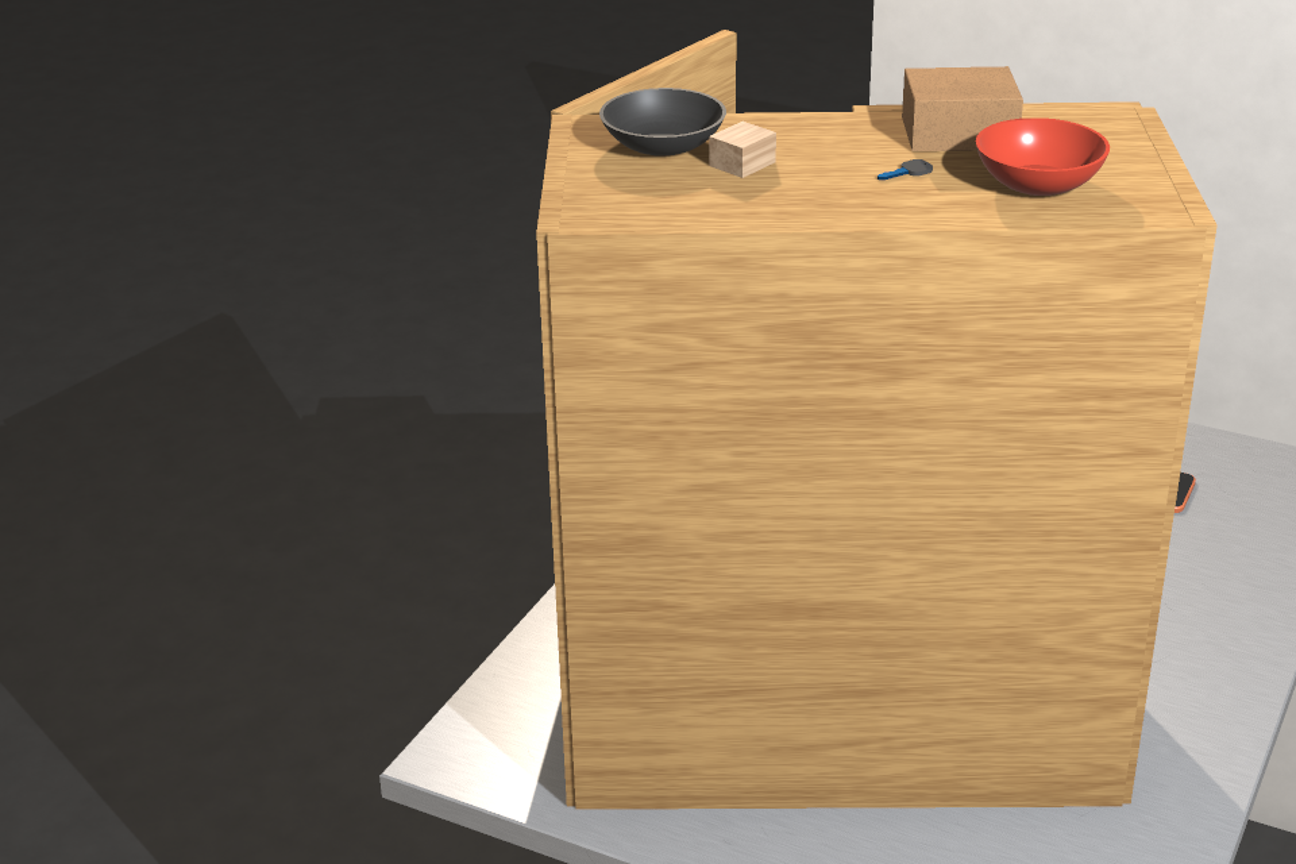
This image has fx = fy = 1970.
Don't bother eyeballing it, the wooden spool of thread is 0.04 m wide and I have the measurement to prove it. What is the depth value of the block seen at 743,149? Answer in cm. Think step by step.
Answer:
Physical size ≈ 5.2 cm
Edges: (709, 149), (775, 149)
Size in the image = 775 - 709 = 66 px
Depth = focal length × physical size / size in the image = 1970 × 5.2 / 66 = 155.2 cm
